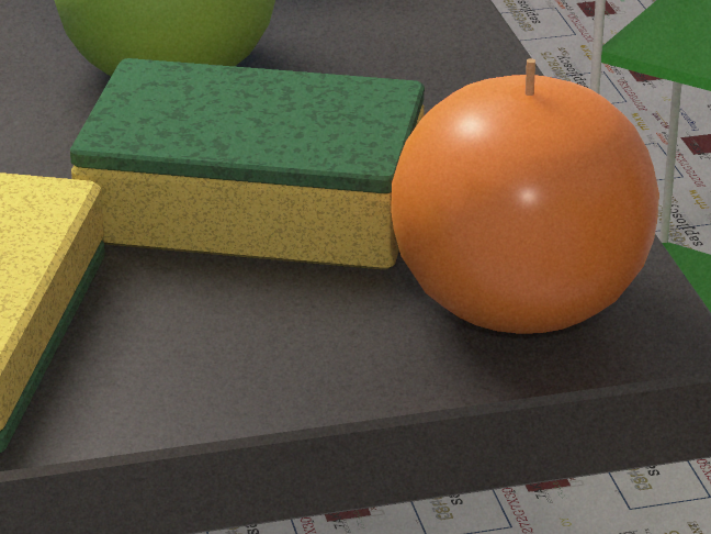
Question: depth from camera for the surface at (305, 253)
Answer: 27.6 inches, roughly.

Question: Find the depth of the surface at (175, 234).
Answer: Depth: 27.8 inches.

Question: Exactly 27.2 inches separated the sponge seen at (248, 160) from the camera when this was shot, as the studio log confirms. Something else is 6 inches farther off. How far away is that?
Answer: It works out to 33.2 inches.

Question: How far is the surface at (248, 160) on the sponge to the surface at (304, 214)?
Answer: It comes to 0.9 inches.

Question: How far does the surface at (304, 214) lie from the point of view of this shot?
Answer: That's 27.3 inches.

